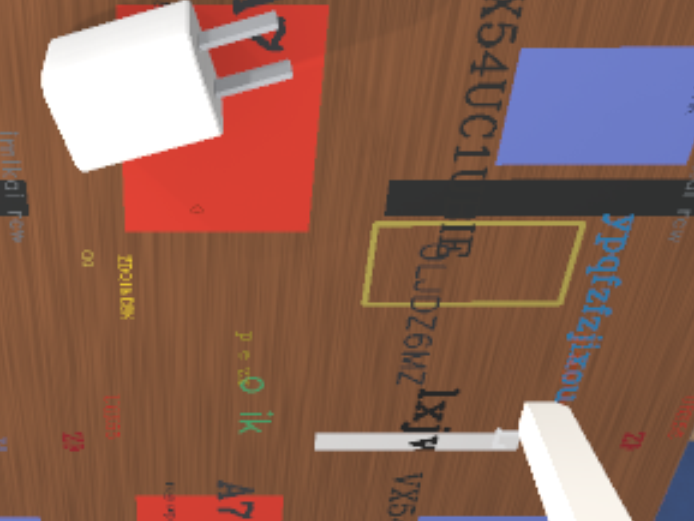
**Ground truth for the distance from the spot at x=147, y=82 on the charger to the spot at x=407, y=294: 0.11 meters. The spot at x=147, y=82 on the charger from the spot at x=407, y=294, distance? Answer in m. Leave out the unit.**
0.11

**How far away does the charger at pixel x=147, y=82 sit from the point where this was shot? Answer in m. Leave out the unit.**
0.2

